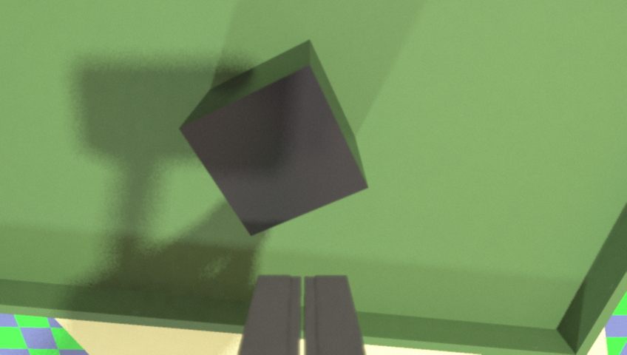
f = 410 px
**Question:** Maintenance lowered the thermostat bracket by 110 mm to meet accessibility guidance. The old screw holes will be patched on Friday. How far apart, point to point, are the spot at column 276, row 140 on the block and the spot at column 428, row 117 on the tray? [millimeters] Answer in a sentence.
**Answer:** The 3D distance between the spot at column 276, row 140 on the block and the spot at column 428, row 117 on the tray comes to 71 mm.

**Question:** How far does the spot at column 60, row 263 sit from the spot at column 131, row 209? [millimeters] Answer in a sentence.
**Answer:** Between the spot at column 131, row 209 and the spot at column 60, row 263, the distance is 49 mm.

